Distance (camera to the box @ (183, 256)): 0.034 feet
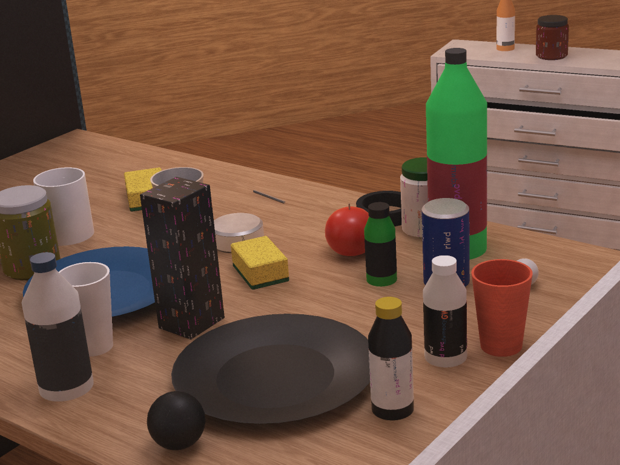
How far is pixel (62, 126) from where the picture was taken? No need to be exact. approximately 8 feet
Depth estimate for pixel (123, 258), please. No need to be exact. approximately 6 feet
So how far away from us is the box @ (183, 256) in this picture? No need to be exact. That 0.034 feet doesn't fit this picture. I'd estimate 5 feet.
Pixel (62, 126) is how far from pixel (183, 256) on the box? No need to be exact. approximately 3 feet
